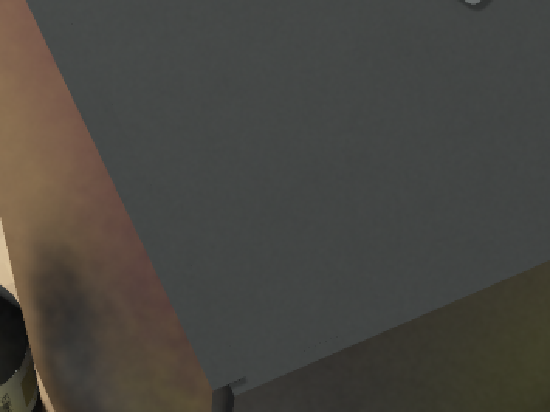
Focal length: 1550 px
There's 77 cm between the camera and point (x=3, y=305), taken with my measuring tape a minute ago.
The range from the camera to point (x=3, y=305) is 77 cm.
